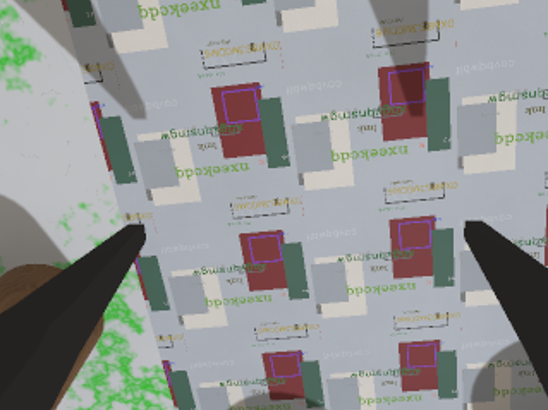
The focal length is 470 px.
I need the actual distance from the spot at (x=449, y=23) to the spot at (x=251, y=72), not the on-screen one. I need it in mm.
Around 81 millimeters.
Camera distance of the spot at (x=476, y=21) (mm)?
The depth is 169 millimeters.
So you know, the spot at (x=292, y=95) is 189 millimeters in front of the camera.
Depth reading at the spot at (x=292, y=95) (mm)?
You said it's 189 millimeters.
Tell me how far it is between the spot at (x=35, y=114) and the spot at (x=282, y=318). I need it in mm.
It comes to 147 millimeters.
